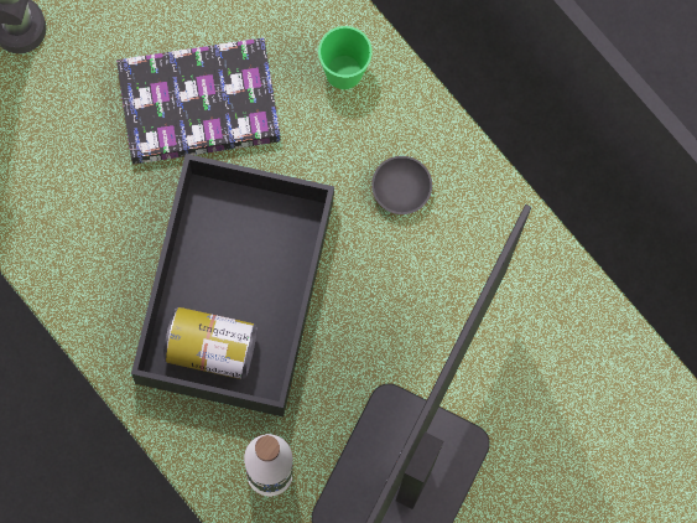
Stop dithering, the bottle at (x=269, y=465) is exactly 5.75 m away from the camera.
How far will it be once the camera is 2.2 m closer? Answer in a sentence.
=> It works out to 3.55 m.
